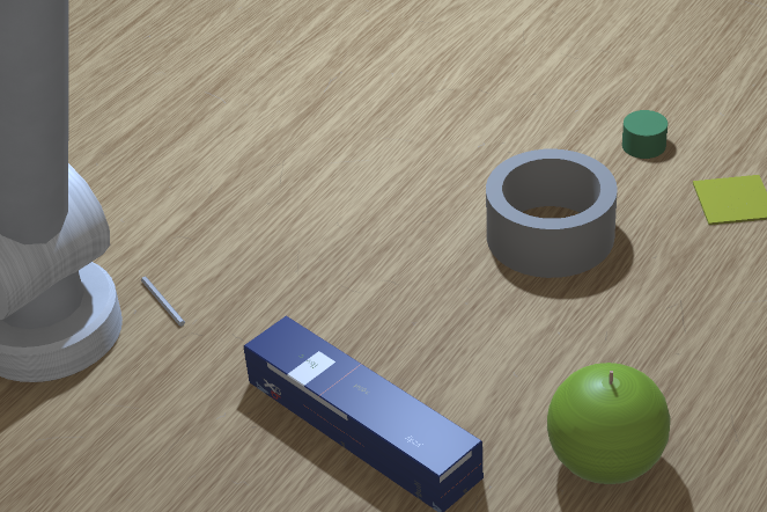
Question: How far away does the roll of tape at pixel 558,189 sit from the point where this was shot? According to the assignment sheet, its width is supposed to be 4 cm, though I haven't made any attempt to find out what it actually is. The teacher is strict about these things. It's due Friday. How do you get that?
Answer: Actual size: about 9.8 cm
Edge pixels: (486, 213), (614, 213)
Size in pixels = 614 - 486 = 128 px
Focal length: about 1520 px
Depth = focal length * actual size / size in pixels = 1520 * 9.8 / 128 = 116.4 cm
